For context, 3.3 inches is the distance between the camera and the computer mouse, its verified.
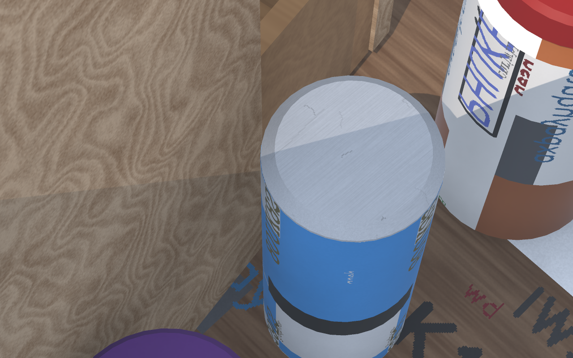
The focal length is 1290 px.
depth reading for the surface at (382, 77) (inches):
20.9
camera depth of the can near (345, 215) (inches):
14.1
